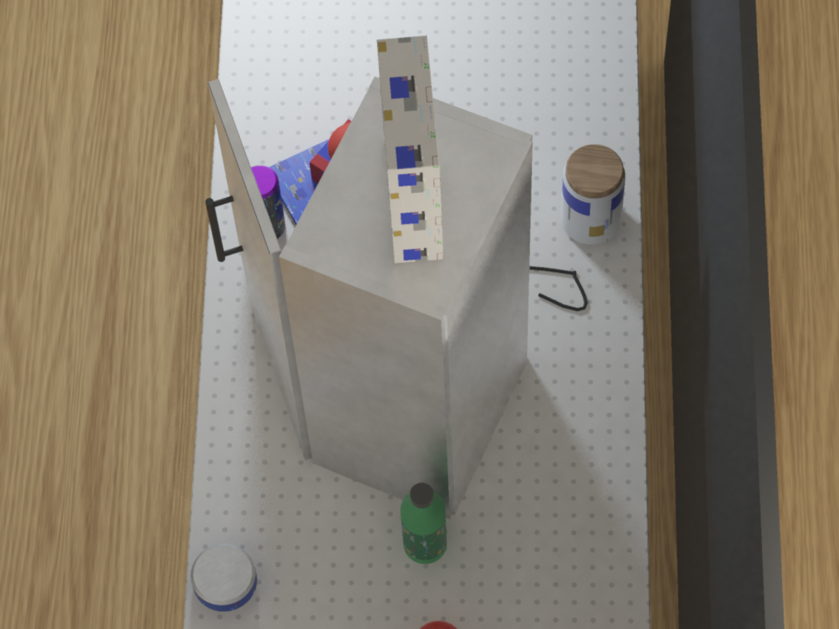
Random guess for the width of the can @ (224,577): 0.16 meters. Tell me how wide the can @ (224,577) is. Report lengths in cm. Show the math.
Distance: about 332.6 cm
Opposite edges: (191, 577), (256, 577)
Size in pixels = 256 - 191 = 65 px
Focal length: about 2550 px
Actual size = distance * size in pixels / focal length = 332.6 * 65 / 2550 = 8.5 cm
